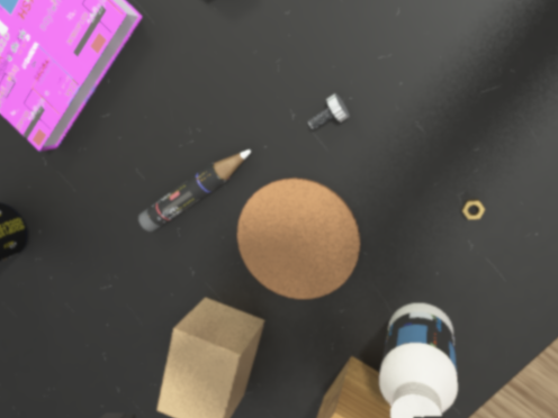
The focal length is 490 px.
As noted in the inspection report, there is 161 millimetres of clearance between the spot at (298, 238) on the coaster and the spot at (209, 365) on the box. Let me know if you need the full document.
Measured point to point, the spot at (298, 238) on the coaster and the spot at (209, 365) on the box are 161 millimetres apart.
